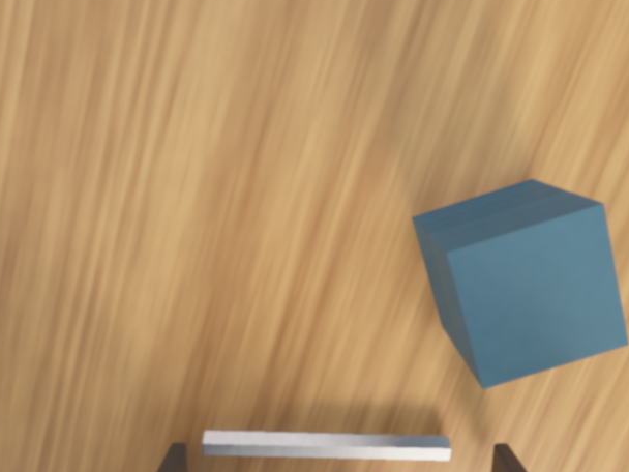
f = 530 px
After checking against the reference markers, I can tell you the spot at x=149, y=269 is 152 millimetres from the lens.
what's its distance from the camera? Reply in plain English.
That's 152 millimetres.
